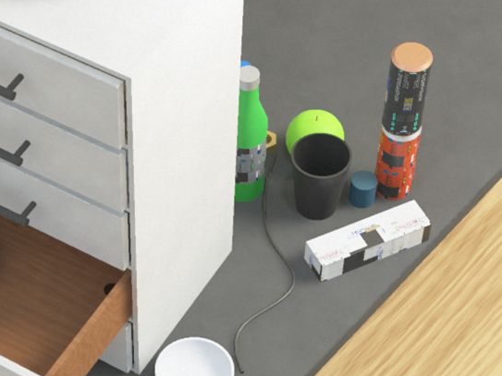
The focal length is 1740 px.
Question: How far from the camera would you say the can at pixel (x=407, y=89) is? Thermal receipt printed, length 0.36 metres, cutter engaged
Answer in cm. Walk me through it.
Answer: True size ≈ 5.2 cm
Edge pixels: (387, 86), (426, 92)
Size in pixels = √((426 − 387)² + (92 − 86)²) = 39 px
Depth = focal length × true size / size in pixels = 1740 × 5.2 / 39 = 232.0 cm
